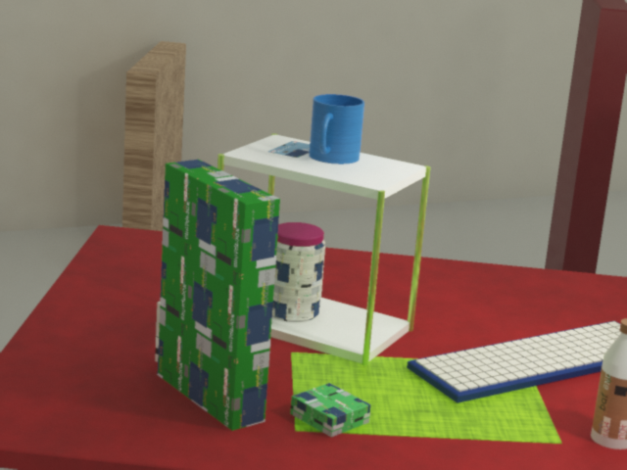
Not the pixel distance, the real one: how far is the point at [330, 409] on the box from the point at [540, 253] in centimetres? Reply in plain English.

Straight-line distance, the point at [330, 409] on the box to the point at [540, 253]: 289 centimetres.

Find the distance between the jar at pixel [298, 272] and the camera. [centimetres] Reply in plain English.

The camera depth at the jar at pixel [298, 272] is 207 centimetres.

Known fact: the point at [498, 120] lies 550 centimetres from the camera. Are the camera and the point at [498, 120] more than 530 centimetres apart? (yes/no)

Yes.

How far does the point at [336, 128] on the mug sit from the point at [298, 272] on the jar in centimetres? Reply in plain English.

Straight-line distance, the point at [298, 272] on the jar to the point at [336, 128] on the mug: 26 centimetres.

